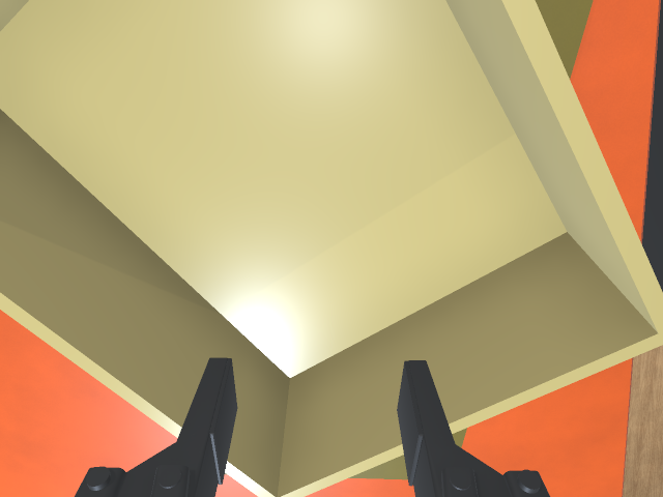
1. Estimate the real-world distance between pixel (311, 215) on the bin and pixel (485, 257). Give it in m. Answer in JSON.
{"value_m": 0.103}
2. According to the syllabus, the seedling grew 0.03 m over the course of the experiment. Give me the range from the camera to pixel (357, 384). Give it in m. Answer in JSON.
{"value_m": 0.271}
